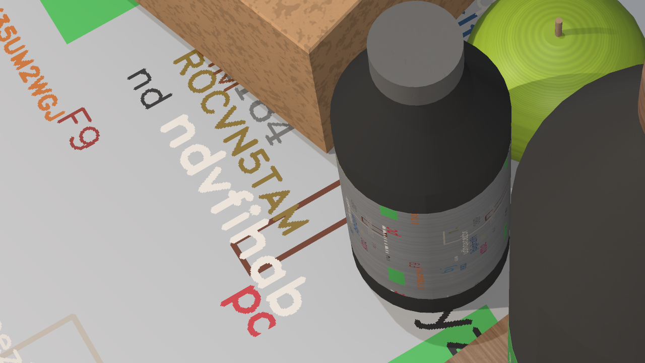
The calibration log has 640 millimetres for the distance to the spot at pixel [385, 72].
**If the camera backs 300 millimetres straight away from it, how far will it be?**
That comes to 940 millimetres.

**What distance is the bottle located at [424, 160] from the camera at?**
The depth is 667 millimetres.

